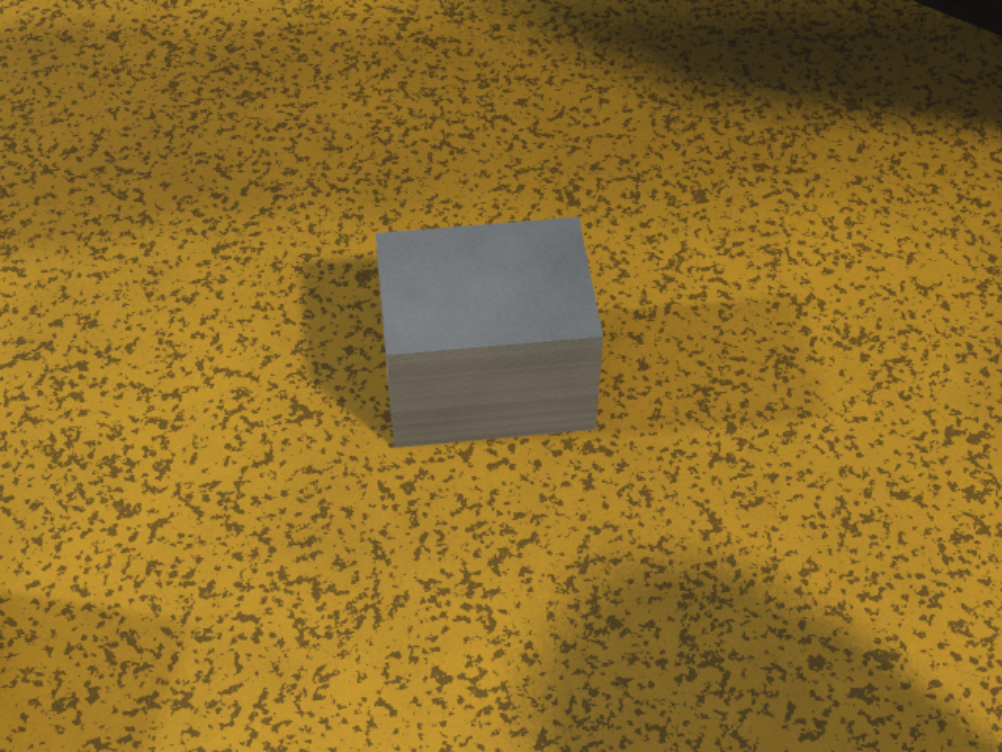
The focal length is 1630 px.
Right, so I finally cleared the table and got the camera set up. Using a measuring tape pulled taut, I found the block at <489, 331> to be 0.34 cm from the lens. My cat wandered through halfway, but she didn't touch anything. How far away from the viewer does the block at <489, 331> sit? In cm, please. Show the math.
0.34 cm can't be right, so I'll go by the picture.
True size ~ 4.5 cm
Opposite edges: (384, 340), (599, 321)
Size in pixels = sqrt((599 - 384)**2 + (340 - 321)**2) = 216 px
Depth = focal length * true size / size in pixels = 1630 * 4.5 / 216 = 34.0 cm
